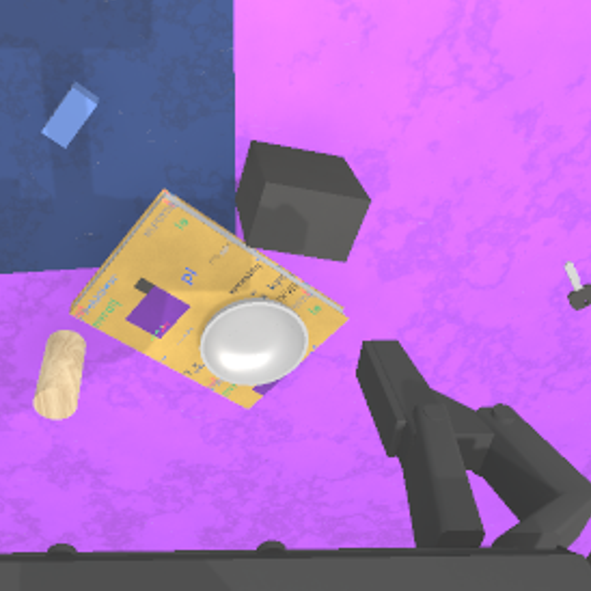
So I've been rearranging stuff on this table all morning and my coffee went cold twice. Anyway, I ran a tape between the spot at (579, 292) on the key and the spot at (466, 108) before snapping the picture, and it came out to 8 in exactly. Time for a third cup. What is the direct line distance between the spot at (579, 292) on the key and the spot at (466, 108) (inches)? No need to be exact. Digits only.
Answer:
8
